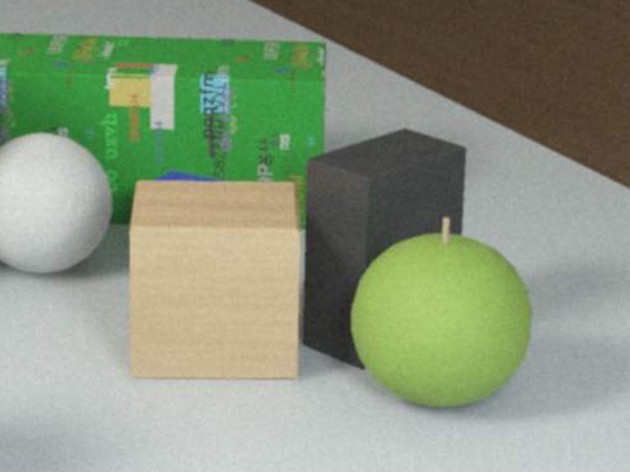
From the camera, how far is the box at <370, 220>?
approximately 90.2 cm
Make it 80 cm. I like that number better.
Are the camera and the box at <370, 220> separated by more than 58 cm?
yes
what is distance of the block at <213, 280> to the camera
approximately 89.6 cm
